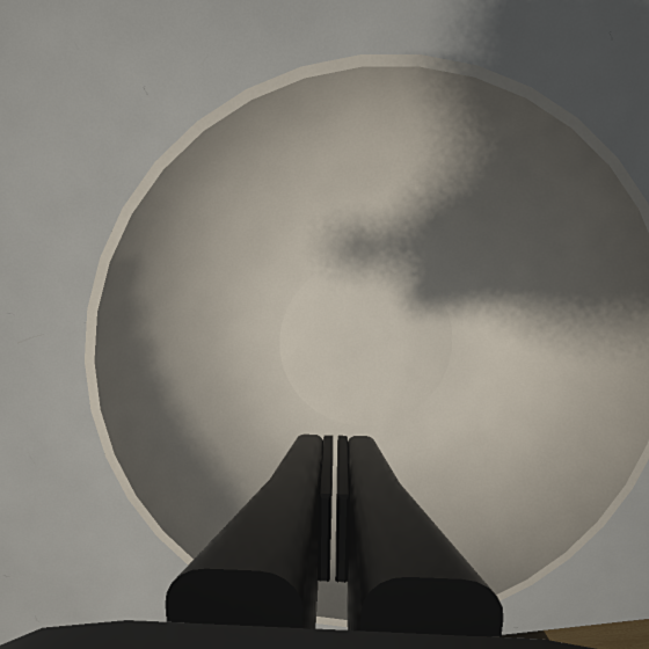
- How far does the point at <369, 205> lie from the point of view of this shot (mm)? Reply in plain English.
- 157 mm, roughly.
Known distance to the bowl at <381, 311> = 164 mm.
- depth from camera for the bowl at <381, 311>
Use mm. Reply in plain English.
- 164 mm.
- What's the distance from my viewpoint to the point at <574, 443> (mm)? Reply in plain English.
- That's 147 mm.
